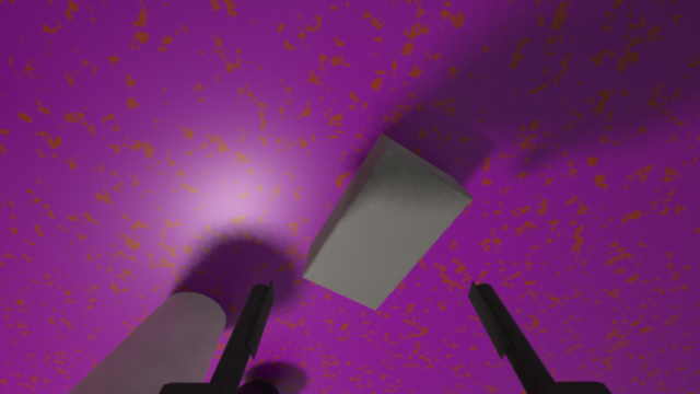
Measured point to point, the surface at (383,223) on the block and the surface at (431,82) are 8.7 cm apart.
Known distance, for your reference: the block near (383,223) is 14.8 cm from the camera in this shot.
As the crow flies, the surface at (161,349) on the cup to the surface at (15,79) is 18.7 cm.
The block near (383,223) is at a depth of 14.8 cm.
